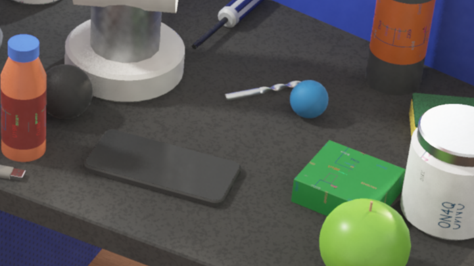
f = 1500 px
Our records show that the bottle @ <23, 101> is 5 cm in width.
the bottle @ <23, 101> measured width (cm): 5
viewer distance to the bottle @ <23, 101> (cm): 167
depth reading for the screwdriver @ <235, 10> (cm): 196
